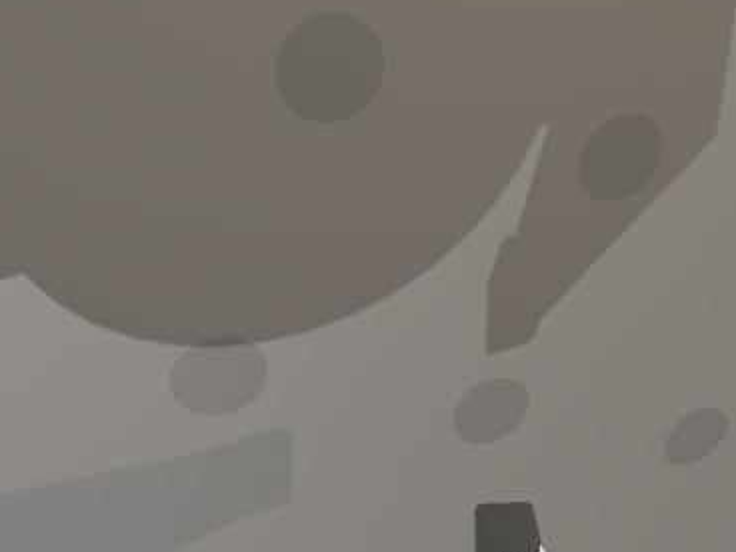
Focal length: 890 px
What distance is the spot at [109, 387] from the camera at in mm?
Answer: About 134 millimeters.
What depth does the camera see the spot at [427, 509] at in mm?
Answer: About 169 millimeters.
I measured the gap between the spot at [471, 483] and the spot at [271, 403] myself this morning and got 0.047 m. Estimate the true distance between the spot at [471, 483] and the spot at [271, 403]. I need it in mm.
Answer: 47 millimeters.
